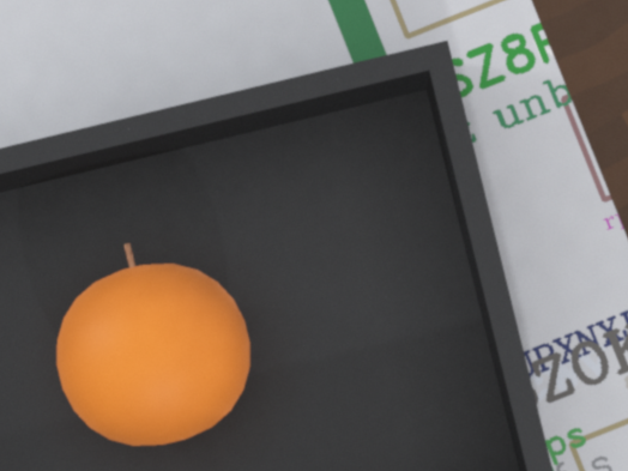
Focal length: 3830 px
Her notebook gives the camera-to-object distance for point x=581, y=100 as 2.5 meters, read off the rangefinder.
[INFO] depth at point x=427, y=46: 1.6 meters.
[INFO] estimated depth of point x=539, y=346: 1.6 meters.
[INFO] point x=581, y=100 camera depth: 2.5 meters.
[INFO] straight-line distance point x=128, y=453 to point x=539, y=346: 0.2 meters.
